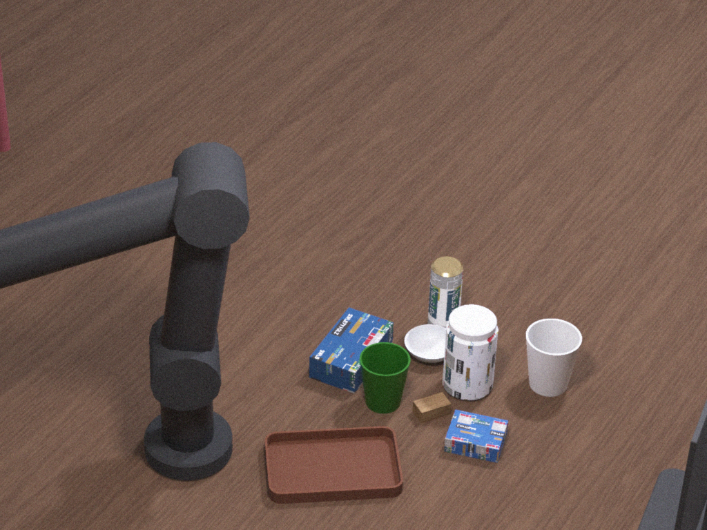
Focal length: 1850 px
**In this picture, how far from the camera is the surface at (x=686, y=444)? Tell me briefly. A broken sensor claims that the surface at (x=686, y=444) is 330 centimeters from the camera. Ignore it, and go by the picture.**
292 centimeters or so.

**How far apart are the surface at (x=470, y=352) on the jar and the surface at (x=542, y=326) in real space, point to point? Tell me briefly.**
Roughly 15 centimeters in a straight line.

